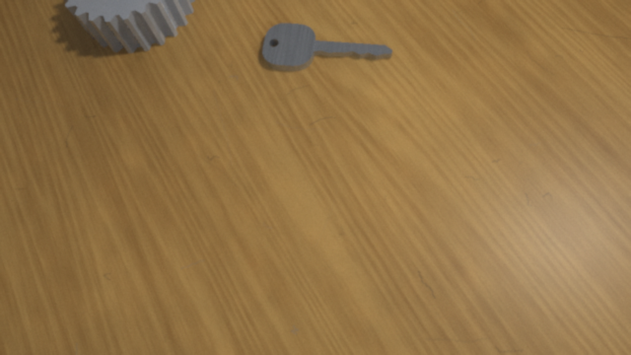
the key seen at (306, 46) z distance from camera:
17 centimeters
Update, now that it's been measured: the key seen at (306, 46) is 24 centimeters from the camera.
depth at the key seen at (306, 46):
24 centimeters
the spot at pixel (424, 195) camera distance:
21 centimeters
